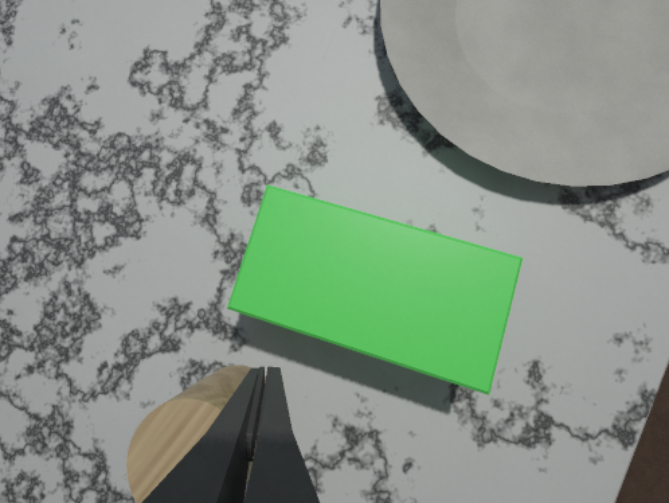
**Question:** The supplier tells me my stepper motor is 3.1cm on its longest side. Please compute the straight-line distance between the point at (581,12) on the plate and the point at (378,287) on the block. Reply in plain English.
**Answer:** My estimate is 20.4cm.

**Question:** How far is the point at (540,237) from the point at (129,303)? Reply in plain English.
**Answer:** About 23.8cm.

